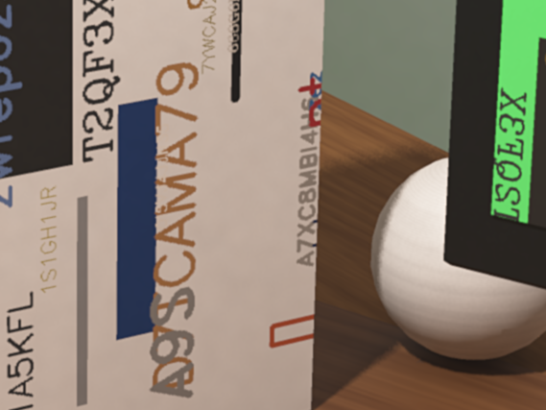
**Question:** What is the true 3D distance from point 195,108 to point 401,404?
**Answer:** 4.4 in.

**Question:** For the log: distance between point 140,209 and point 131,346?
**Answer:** 1.5 in.

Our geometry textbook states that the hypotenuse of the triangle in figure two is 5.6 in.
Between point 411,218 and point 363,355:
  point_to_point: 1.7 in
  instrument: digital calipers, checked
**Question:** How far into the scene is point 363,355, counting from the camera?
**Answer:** 28.7 in.

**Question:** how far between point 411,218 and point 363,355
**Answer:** 1.7 in.

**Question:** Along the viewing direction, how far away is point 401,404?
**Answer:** 27.7 in.

